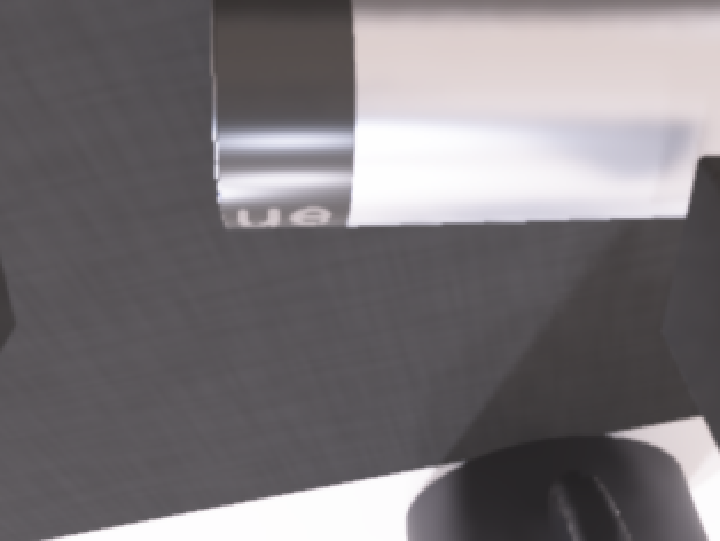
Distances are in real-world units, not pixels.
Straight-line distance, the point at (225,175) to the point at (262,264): 62 mm.
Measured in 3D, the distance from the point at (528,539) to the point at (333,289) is 80 mm.
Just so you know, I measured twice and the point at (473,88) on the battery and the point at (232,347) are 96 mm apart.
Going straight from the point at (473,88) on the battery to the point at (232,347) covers 96 mm.
